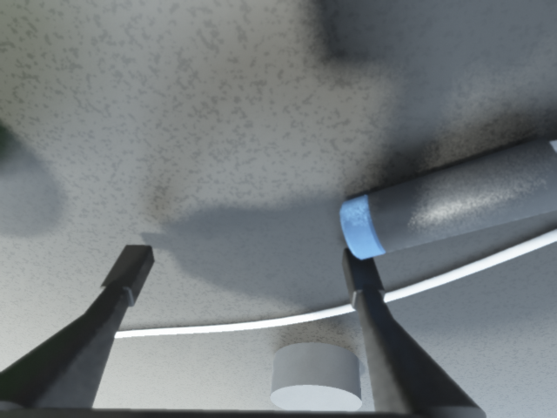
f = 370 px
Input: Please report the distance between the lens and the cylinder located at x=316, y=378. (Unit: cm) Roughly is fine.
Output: The distance between the lens and the cylinder located at x=316, y=378 is 18 cm.
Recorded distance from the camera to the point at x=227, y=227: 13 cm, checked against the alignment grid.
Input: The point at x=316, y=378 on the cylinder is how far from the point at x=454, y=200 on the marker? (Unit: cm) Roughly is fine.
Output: Taking depth into account, the point at x=454, y=200 on the marker and the point at x=316, y=378 on the cylinder are 12 cm apart.
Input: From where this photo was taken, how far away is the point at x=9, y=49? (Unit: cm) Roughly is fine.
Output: The distance between the lens and the point at x=9, y=49 is 9 cm.
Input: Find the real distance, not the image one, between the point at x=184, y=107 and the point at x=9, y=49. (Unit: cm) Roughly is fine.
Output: The distance from the point at x=184, y=107 to the point at x=9, y=49 is 4 cm.
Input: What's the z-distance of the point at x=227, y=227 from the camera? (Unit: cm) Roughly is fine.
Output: Along the camera's viewing axis, the point at x=227, y=227 is 13 cm out.
